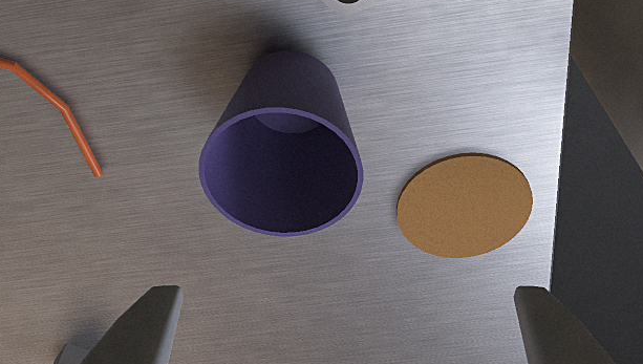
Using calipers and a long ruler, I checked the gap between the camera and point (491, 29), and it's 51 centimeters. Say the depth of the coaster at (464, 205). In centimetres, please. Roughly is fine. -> 62 centimeters
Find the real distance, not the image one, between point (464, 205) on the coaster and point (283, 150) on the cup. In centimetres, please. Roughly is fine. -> 20 centimeters
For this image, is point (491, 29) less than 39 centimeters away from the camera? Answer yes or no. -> no
